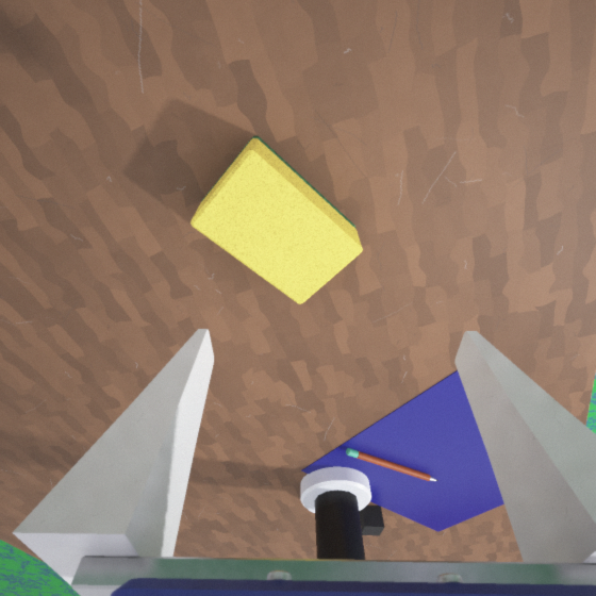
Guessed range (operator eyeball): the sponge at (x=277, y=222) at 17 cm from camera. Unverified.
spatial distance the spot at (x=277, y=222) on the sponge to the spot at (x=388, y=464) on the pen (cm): 35.3
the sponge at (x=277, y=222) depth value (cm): 23.3
